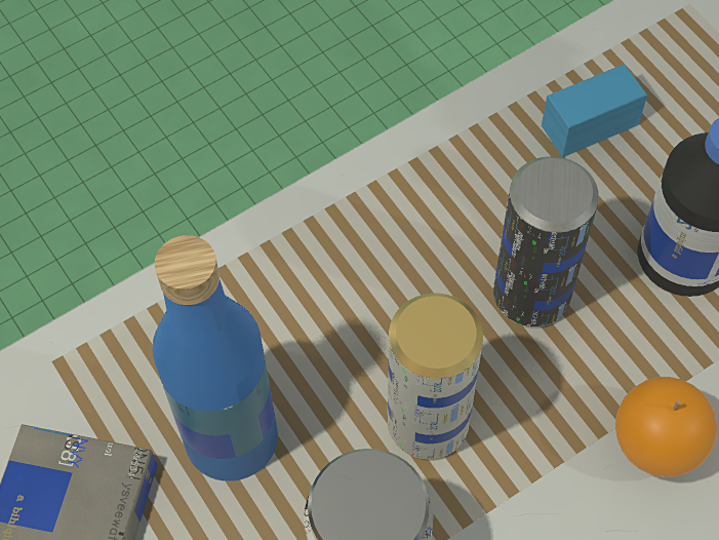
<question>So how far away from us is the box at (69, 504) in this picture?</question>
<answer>0.794 m</answer>
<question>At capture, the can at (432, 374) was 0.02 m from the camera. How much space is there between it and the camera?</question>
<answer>I think there's been a mix-up: it looks like 0.719 m, not 0.02 m.</answer>
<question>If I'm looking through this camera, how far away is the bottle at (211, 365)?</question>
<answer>0.695 m</answer>
